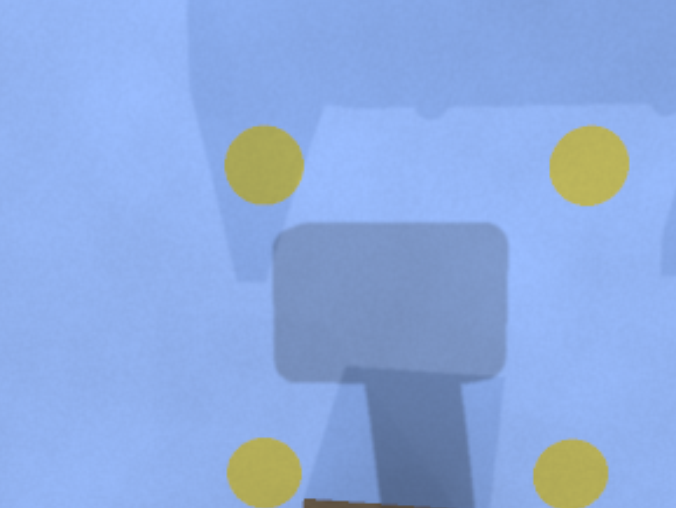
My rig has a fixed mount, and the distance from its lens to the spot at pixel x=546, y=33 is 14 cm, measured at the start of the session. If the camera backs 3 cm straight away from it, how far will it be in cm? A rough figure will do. 17 cm
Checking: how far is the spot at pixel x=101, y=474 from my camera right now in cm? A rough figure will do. about 15 cm
